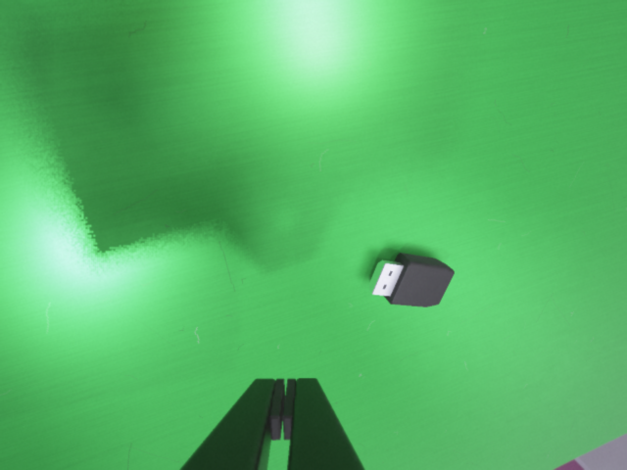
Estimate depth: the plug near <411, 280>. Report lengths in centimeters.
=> approximately 15 cm
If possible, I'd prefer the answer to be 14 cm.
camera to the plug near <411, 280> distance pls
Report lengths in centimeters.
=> approximately 15 cm
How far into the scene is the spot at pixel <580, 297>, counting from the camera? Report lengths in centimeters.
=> approximately 22 cm
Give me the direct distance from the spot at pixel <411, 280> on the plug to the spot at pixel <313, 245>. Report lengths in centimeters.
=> approximately 4 cm
